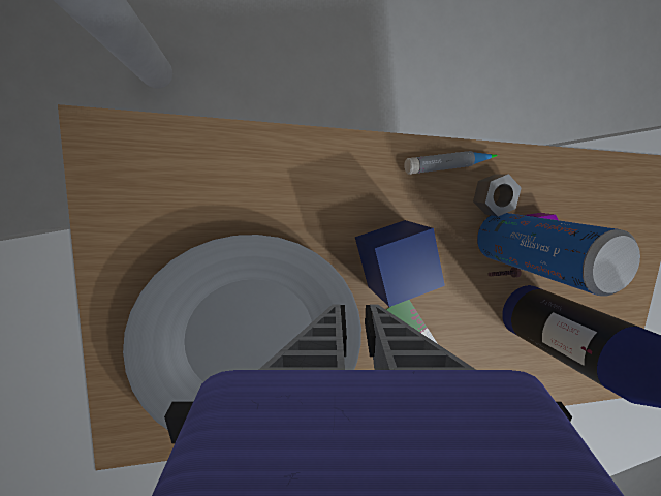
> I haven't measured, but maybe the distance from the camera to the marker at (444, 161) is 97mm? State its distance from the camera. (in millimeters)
It's about 339 millimetres away.
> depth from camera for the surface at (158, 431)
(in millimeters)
The camera is 343 millimetres from the surface at (158, 431).
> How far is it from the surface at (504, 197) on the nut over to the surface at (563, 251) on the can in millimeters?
roughly 111 millimetres
